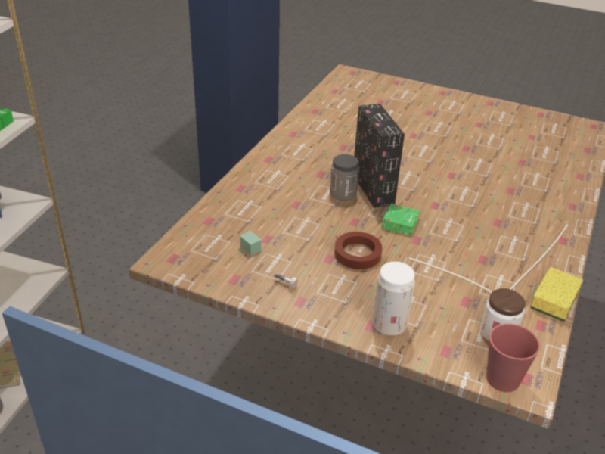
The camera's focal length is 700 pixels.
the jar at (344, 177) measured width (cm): 7
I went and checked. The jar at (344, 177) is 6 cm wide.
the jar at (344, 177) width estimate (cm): 6
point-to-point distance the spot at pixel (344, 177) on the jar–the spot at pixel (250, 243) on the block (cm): 27
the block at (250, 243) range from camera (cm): 137
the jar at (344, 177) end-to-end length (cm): 10
